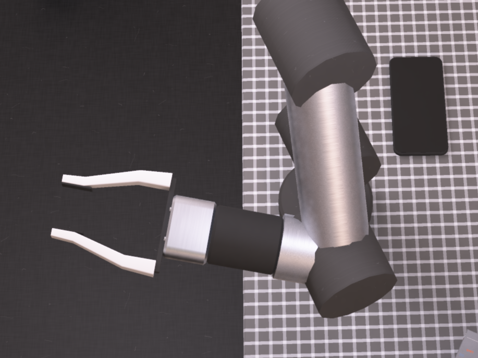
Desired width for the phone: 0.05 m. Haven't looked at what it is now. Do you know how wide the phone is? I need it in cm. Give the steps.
Distance ≈ 178.5 cm
Endpoints: (391, 107), (445, 105)
Apparent span = √((445 - 391)² + (107 - 105)²) = 54 px
Focal length ≈ 1260 px
Actual span = distance × apparent span / focal length = 178.5 × 54 / 1260 = 7.7 cm
